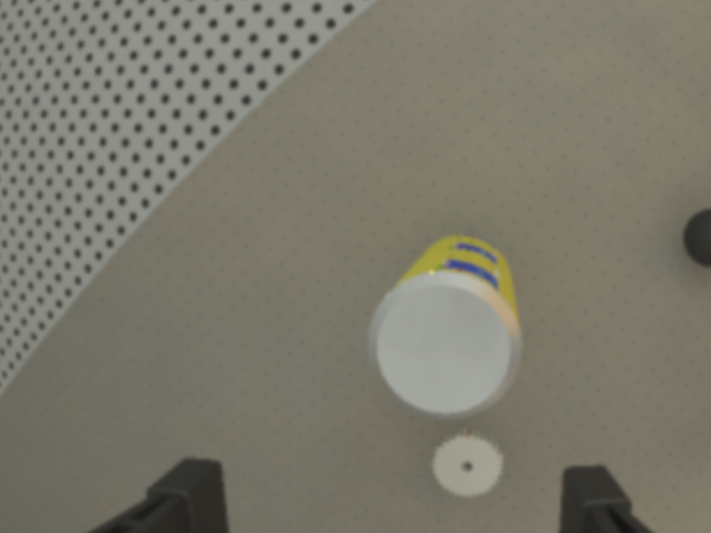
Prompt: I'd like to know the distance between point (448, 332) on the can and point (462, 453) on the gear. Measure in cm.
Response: Straight line: 16.4cm.

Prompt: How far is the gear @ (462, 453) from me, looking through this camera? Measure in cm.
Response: Roughly 33.4cm from the viewpoint.

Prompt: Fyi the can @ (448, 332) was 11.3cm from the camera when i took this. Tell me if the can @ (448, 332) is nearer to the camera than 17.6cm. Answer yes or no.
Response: yes

